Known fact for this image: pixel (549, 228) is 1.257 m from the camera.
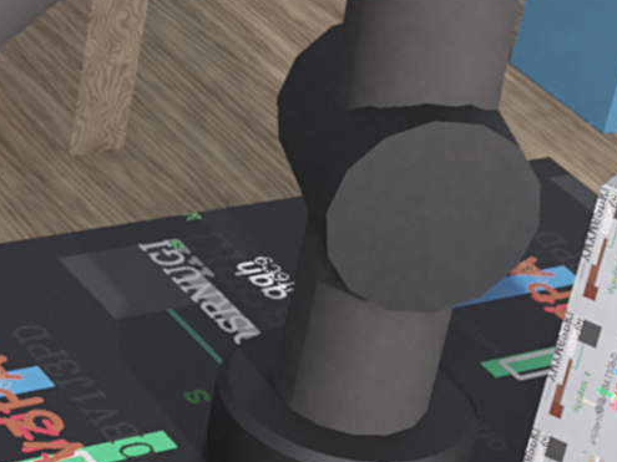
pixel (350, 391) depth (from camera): 0.986 m
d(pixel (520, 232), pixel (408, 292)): 0.049 m
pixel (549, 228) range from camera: 1.257 m
